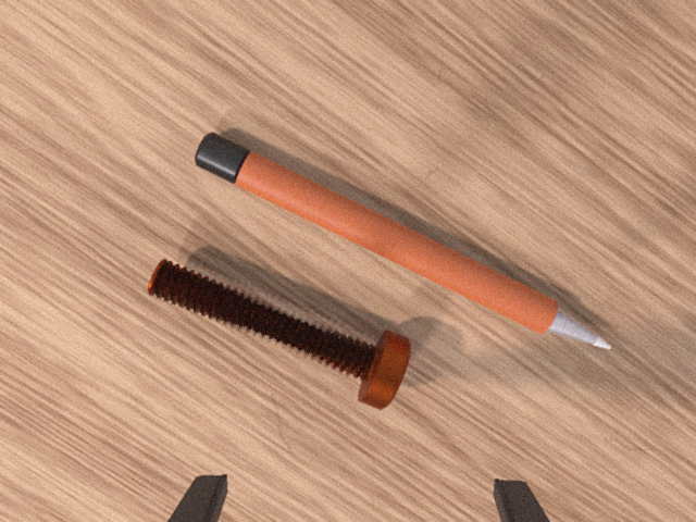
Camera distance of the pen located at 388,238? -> 17.6 cm
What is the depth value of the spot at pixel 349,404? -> 20.2 cm
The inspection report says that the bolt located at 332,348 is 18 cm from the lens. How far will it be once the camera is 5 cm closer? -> 13 cm
